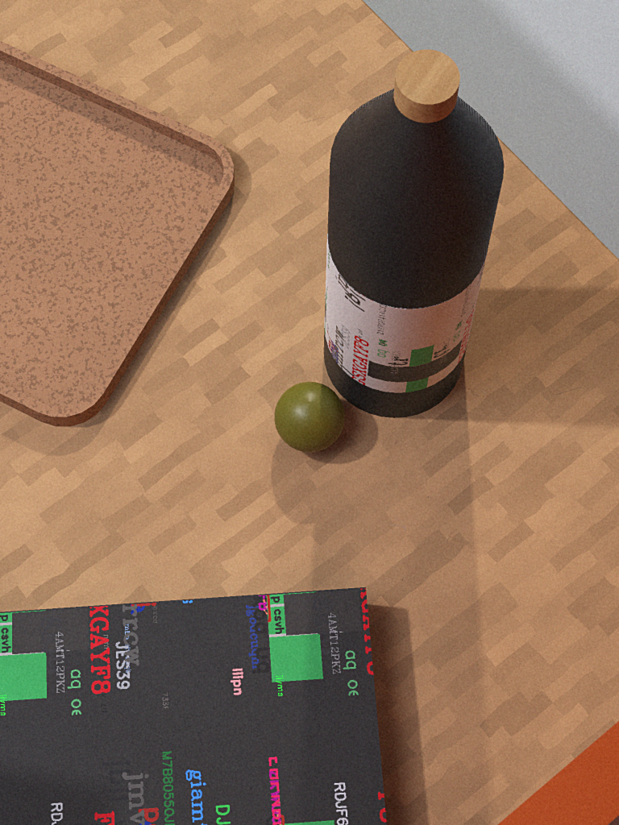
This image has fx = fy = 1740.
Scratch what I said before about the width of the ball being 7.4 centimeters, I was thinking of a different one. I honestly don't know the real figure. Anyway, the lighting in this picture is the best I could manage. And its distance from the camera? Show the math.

Real size ≈ 4.2 cm
Edges: (284, 392), (334, 441)
Size in the image = √((334 − 284)² + (441 − 392)²) = 70 px
Depth = focal length × real size ÷ size in the image = 1740 × 4.2 ÷ 70 = 104.4 cm
